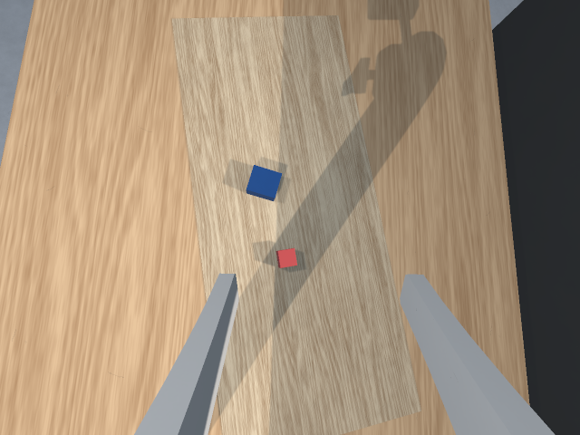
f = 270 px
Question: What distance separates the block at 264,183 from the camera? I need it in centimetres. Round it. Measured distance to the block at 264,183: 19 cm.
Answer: 19 cm

